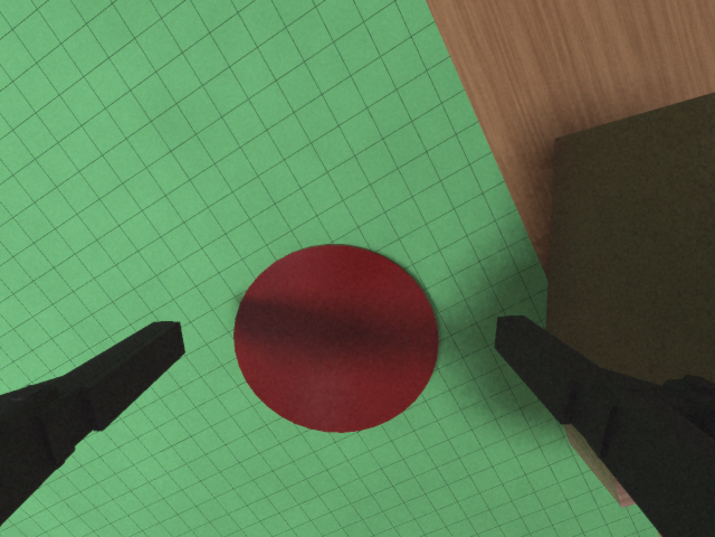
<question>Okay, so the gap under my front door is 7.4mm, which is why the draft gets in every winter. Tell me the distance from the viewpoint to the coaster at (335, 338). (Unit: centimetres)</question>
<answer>13.9 cm, roughly.</answer>
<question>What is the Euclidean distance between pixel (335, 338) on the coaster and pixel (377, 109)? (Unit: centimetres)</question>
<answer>It comes to 9.9 cm.</answer>
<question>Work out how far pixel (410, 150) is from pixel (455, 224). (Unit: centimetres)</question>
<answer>Approximately 3.6 cm.</answer>
